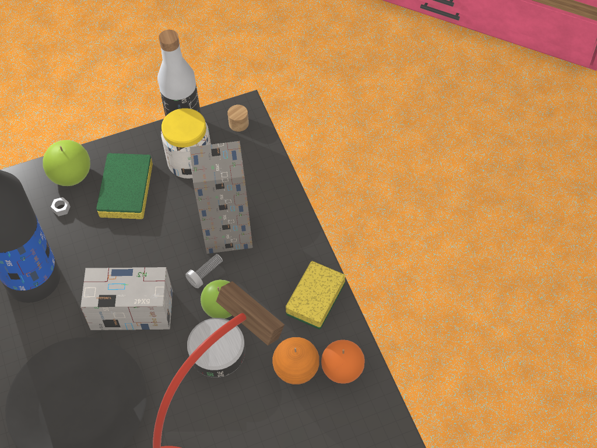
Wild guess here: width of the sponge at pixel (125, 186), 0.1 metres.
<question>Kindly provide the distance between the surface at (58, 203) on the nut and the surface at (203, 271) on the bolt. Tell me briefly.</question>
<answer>Estimated: 0.28 metres.</answer>
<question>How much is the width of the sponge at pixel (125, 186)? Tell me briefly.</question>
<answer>Around 0.08 metres across.</answer>
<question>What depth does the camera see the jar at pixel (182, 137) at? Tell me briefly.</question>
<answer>It's roughly 1.61 metres from the lens.</answer>
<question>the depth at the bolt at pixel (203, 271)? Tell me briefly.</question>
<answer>1.57 metres from the camera.</answer>
